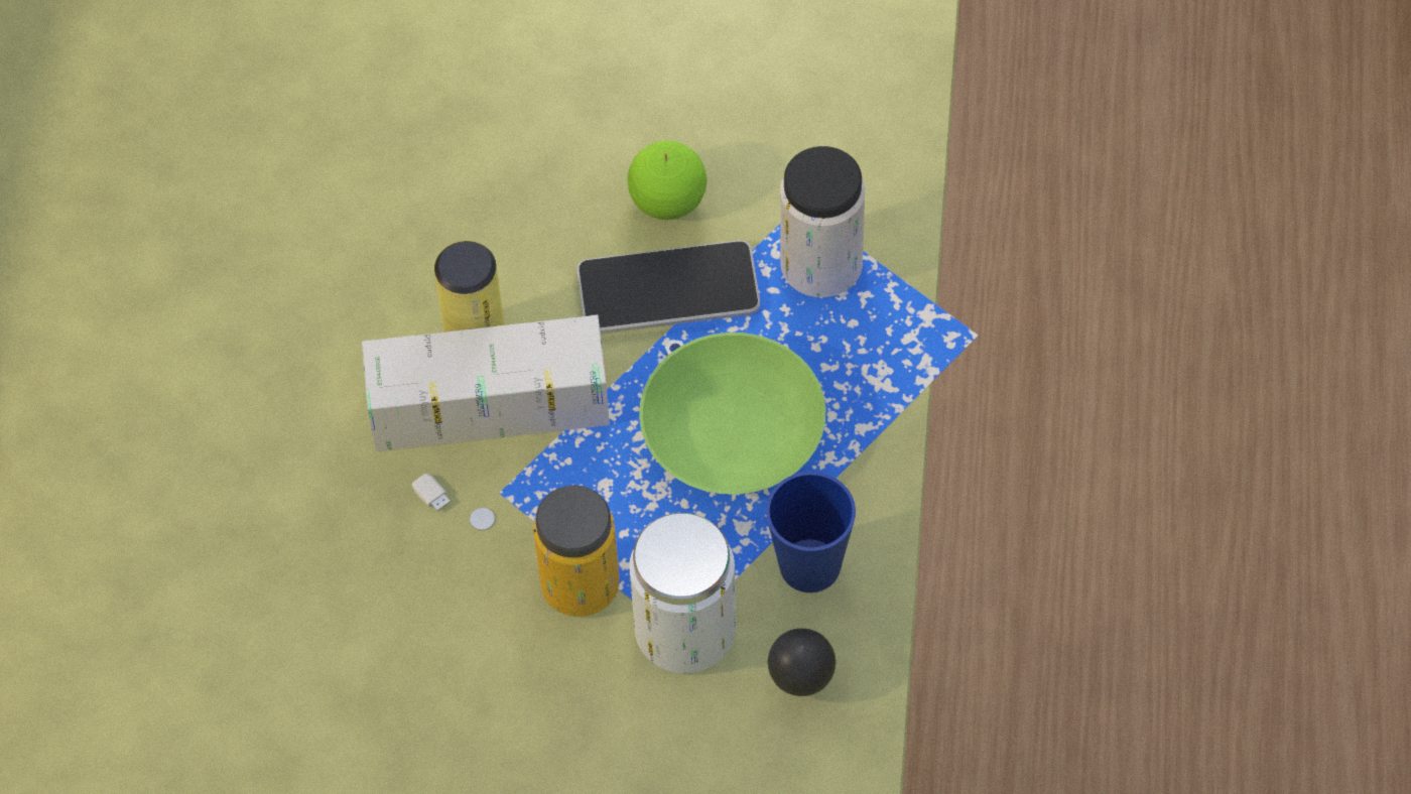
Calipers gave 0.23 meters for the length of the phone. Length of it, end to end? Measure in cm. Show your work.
True span = 23.0 cm (from the question)
So the length is 23.0 cm.
